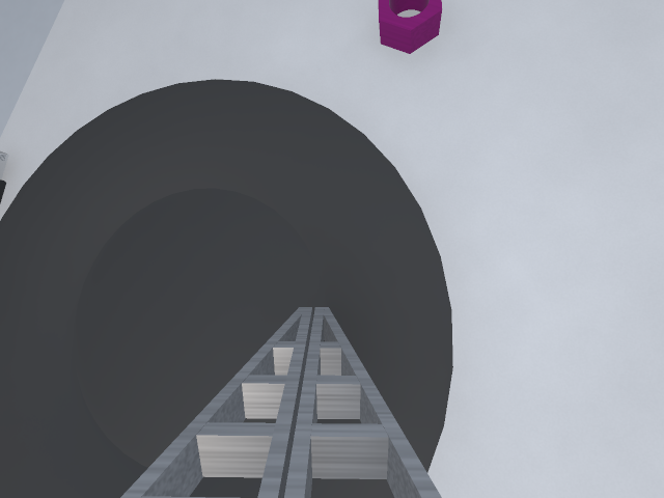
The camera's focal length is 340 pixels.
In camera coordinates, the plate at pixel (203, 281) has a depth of 0.148 metres.
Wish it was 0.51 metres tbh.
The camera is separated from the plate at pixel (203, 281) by 0.148 metres.
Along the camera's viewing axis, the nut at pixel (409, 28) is 0.138 metres out.
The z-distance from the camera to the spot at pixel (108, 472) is 0.14 metres.
